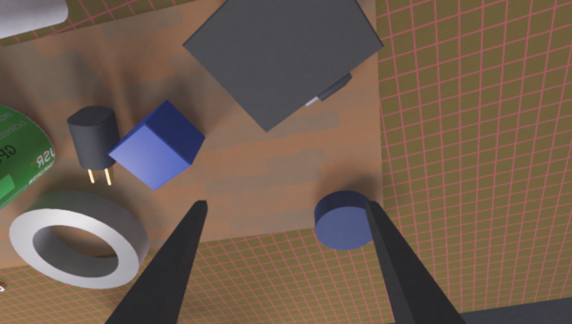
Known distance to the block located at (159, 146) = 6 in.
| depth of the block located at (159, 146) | 6 in |
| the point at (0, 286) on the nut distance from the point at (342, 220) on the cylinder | 12.6 in |
